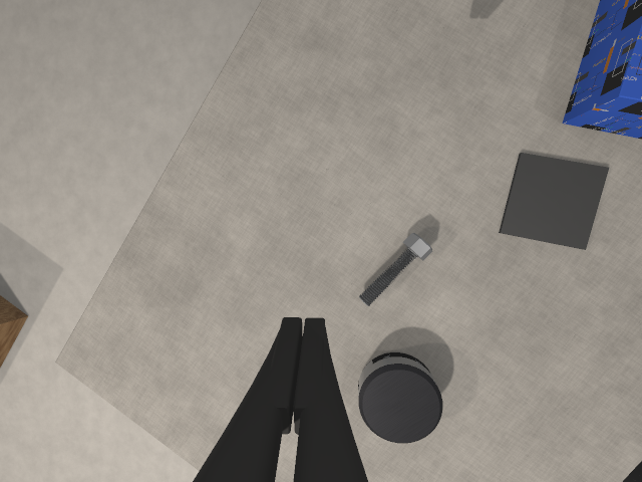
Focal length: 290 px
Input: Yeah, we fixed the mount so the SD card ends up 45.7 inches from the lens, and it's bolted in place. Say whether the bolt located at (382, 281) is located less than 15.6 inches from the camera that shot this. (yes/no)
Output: yes
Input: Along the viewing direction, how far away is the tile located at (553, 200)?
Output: 11.7 inches
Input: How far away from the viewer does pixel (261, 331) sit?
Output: 13.7 inches
